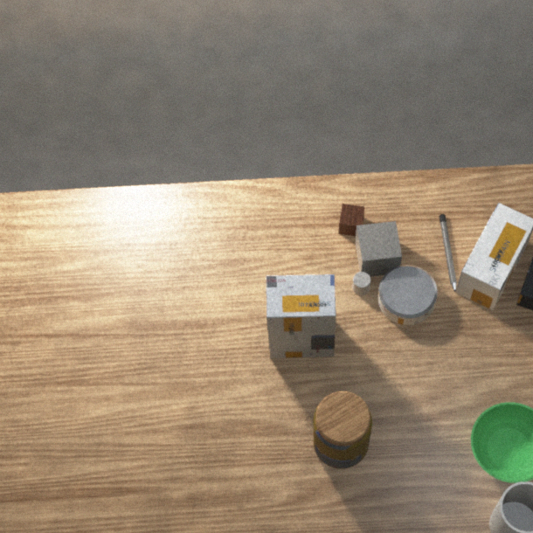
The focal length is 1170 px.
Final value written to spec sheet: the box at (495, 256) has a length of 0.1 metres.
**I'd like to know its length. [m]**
0.1

